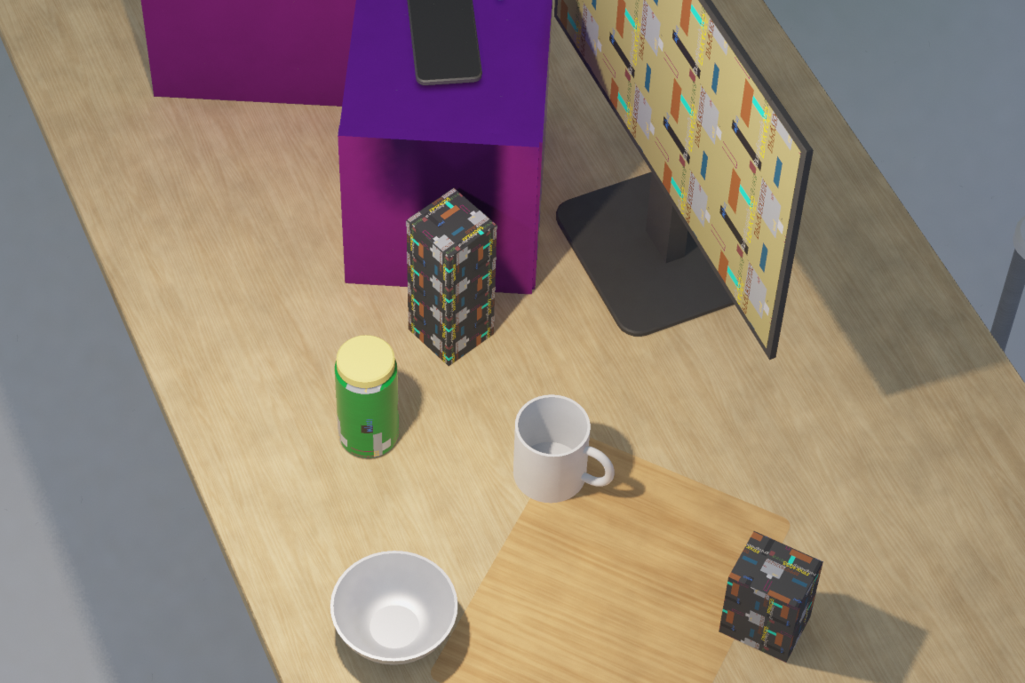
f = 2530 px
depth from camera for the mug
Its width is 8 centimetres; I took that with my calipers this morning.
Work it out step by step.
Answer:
Actual size ≈ 8.0 cm, as given
Opposite edges: (513, 462), (589, 434)
Apparent size = √((589 − 513)² + (462 − 434)²) = 81 px
Depth = focal length × actual size / apparent size = 2530 × 8.0 / 81 = 249.9 cm
